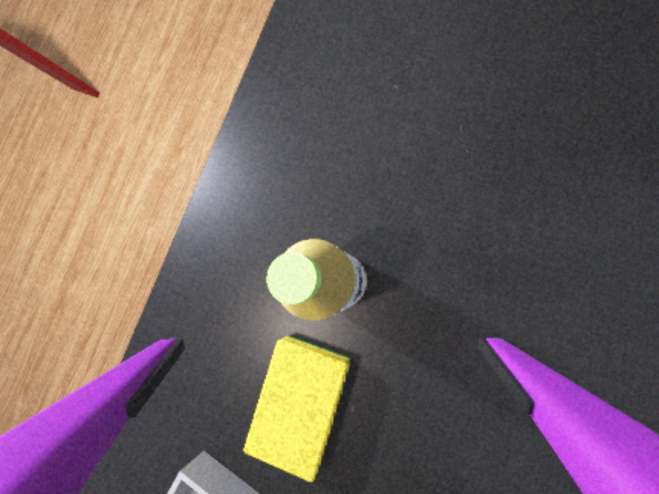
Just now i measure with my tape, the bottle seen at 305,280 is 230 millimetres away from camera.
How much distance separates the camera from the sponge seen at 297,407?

381 millimetres

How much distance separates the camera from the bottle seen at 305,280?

230 millimetres

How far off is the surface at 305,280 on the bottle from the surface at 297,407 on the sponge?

221 millimetres

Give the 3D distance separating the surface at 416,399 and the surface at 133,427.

381 millimetres

